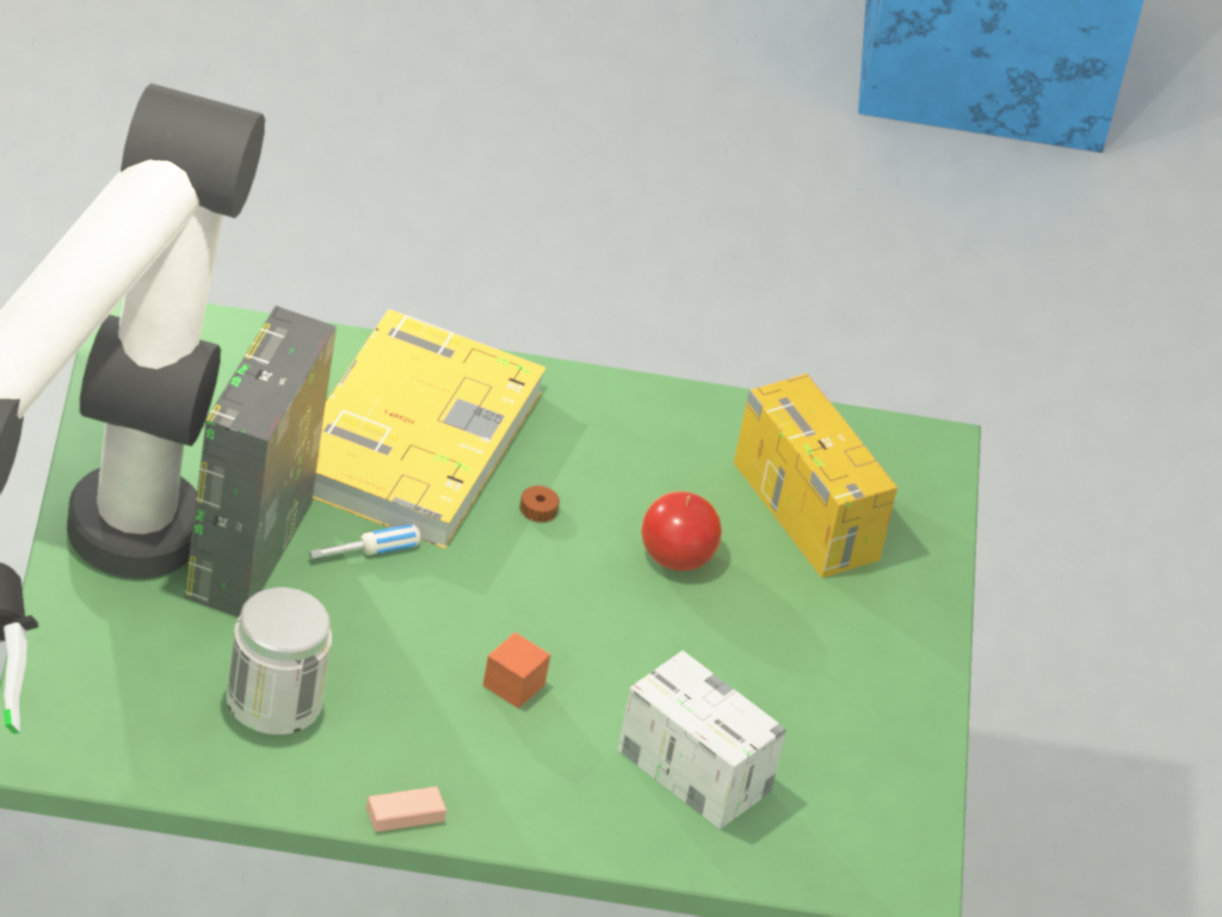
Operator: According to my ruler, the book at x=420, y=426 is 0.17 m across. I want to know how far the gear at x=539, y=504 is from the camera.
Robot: about 4.84 m
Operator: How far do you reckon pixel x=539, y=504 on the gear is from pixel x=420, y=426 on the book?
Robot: about 0.14 m
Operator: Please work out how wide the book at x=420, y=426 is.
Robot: 0.17 m
